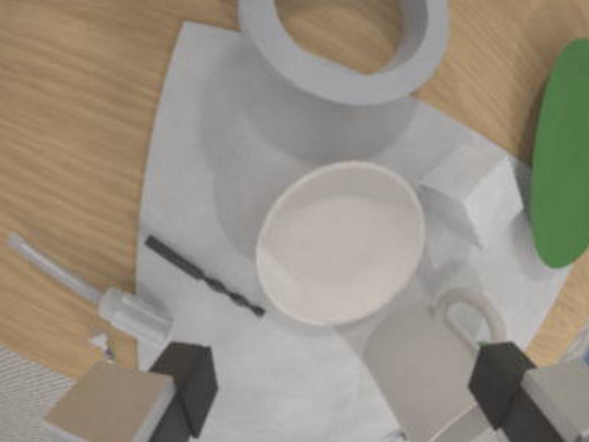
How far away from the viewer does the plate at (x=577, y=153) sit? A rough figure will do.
About 19 cm.
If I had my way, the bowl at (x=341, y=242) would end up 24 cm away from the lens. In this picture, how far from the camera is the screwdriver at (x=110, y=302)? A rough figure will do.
About 14 cm.
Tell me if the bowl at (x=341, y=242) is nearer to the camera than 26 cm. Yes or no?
Yes.
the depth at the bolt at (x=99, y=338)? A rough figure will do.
About 15 cm.
